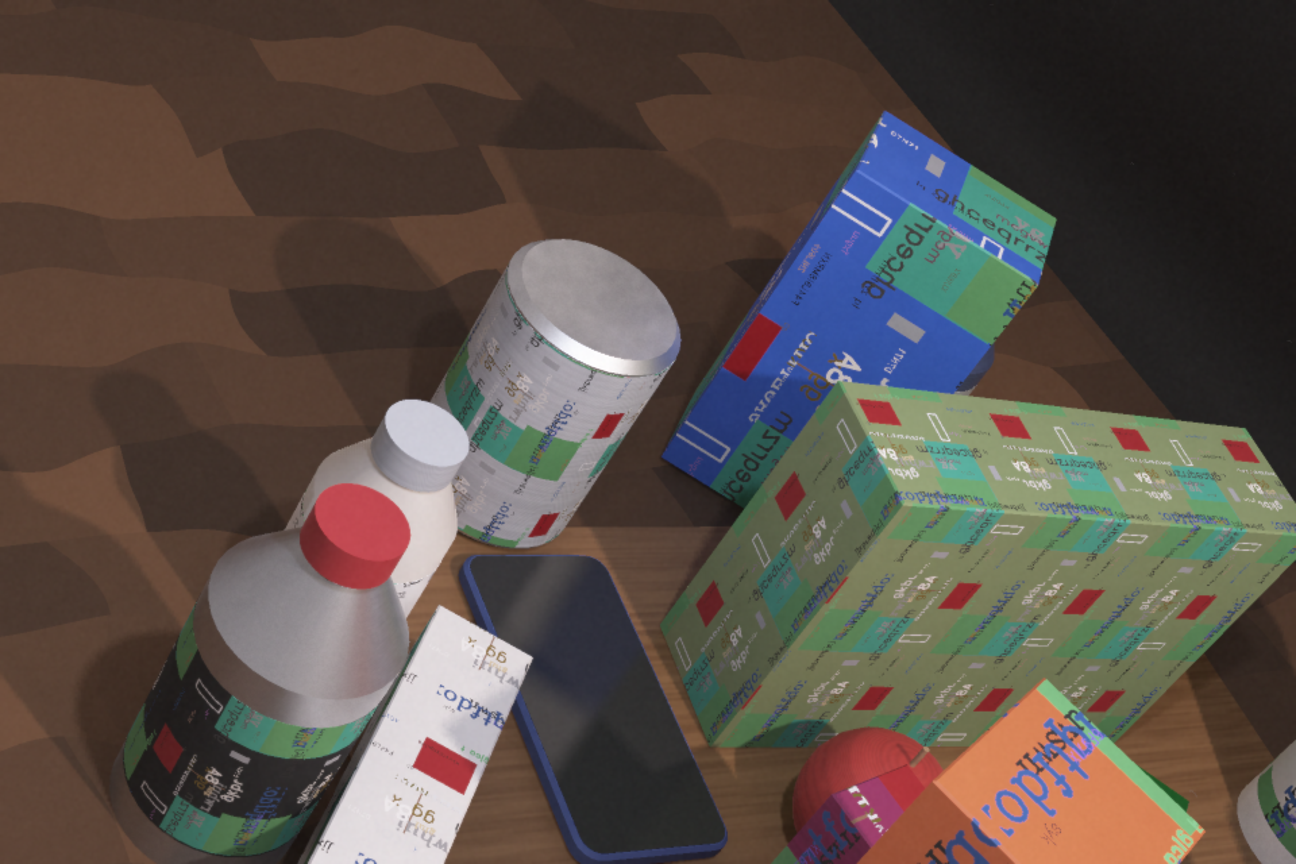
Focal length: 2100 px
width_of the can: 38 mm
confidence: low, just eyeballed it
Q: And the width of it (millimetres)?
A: 71 mm.
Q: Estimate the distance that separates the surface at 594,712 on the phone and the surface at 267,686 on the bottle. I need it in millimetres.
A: 205 mm.
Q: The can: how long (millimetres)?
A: 126 mm.
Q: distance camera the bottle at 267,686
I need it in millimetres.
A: 618 mm.
